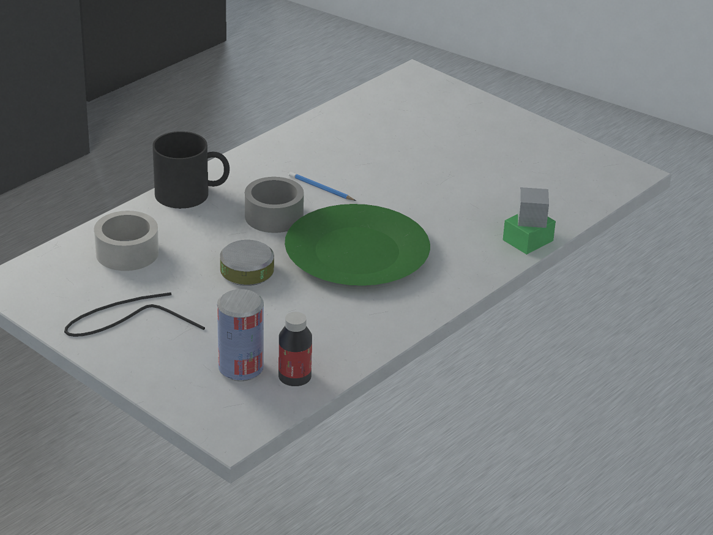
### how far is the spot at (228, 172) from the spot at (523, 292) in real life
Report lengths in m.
Around 1.59m.

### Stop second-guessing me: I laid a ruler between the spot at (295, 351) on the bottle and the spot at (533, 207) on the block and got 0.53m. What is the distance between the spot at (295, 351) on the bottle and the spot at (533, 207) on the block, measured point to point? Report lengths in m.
0.53m.

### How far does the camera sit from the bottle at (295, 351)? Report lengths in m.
Around 2.34m.

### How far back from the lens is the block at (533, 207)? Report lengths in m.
Around 2.65m.

